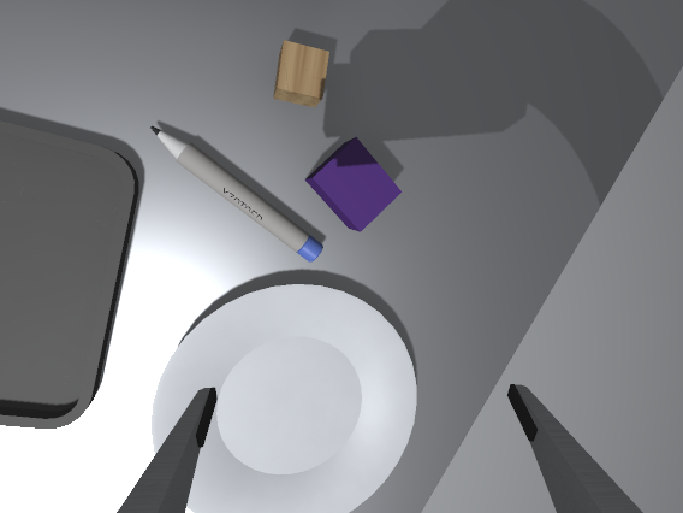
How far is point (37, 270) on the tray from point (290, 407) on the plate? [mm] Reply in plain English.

My estimate is 187 millimetres.

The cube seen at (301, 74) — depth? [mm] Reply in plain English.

The cube seen at (301, 74) sits about 255 millimetres away.

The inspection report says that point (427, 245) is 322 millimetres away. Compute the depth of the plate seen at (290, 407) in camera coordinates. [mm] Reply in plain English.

The depth is 310 millimetres.

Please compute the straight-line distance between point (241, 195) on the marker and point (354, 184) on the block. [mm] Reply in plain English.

73 millimetres

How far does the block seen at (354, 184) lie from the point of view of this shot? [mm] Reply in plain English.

Depth: 270 millimetres.

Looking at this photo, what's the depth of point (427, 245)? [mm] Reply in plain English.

322 millimetres.

